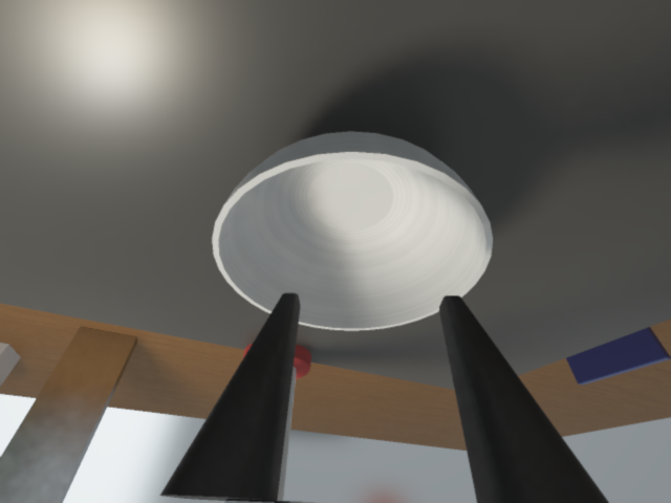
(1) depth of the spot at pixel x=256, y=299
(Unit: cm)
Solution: 20.1 centimetres
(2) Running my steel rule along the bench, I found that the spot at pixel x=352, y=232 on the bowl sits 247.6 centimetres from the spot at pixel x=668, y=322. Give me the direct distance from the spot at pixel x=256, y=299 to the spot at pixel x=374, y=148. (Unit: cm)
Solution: 13 centimetres
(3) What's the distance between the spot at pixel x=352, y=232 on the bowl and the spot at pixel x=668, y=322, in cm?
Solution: 247.6 centimetres
